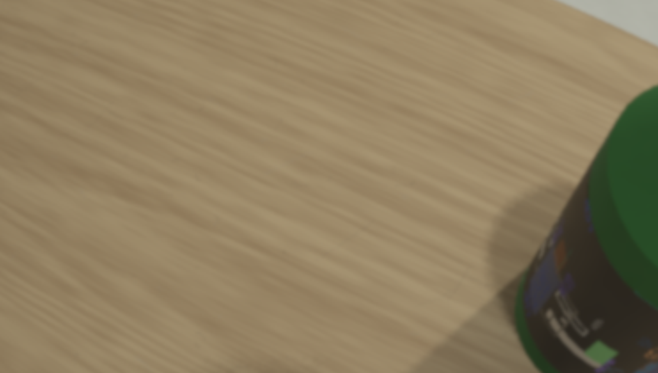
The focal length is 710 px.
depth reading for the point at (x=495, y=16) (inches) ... 13
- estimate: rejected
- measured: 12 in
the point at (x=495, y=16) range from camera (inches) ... 12
